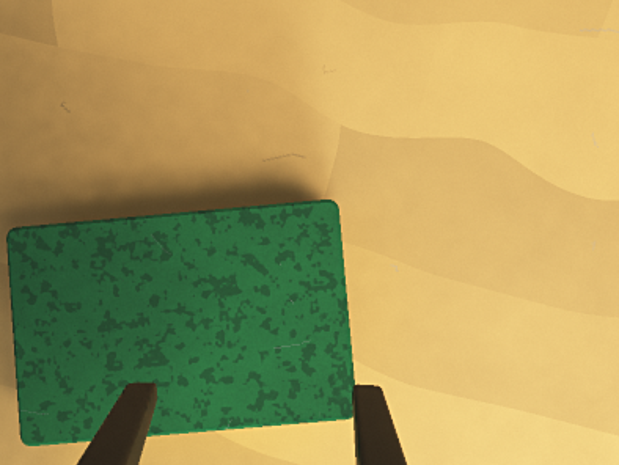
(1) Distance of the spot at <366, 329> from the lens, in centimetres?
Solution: It's about 26.2 cm away.
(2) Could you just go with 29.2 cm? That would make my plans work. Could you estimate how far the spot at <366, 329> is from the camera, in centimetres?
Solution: Close to 26.2 cm.
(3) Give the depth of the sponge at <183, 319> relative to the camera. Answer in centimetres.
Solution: The camera is 22.7 cm from the sponge at <183, 319>.
